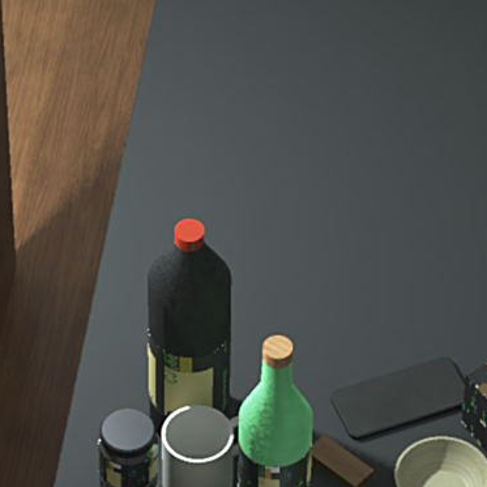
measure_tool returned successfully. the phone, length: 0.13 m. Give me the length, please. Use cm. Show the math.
True size = 13.0 cm (your figure)
So the length is 13.0 cm.
